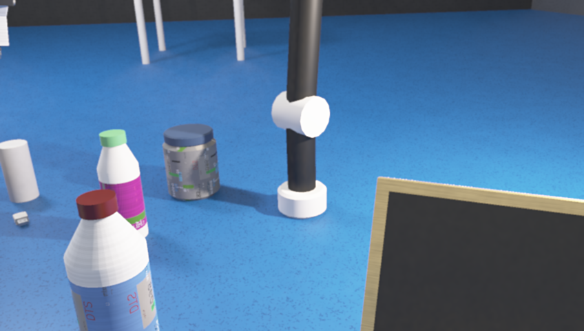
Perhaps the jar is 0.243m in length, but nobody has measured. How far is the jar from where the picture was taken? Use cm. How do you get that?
Physical span ≈ 11.6 cm
Endpoints: (186, 124), (196, 200)
Apparent span = sqrt((196 - 186)^2 + (200 - 124)^2) = 77 px
Focal length ≈ 490 px
Distance from the camera = focal length * physical span / apparent span = 490 * 11.6 / 77 = 73.8 cm
